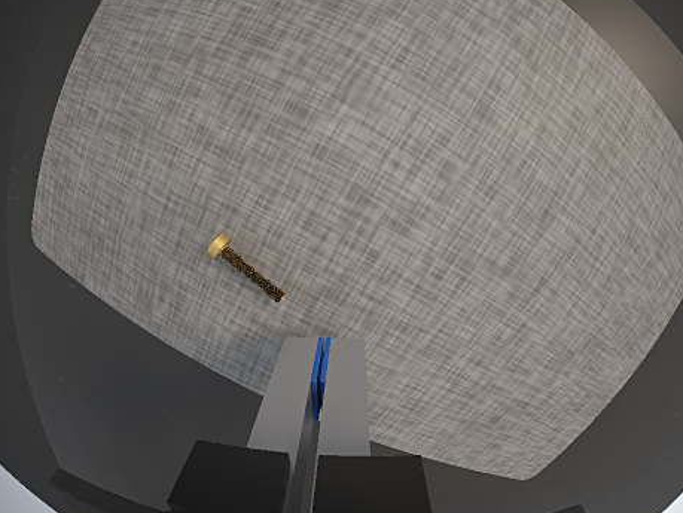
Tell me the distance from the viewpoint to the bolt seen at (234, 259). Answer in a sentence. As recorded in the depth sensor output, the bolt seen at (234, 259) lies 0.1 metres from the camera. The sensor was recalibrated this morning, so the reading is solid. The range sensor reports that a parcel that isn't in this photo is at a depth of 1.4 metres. The bolt seen at (234, 259) has a depth from the camera of 0.1 metres.
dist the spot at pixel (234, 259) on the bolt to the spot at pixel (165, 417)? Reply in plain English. Straight-line distance, the spot at pixel (234, 259) on the bolt to the spot at pixel (165, 417): 0.104 metres.
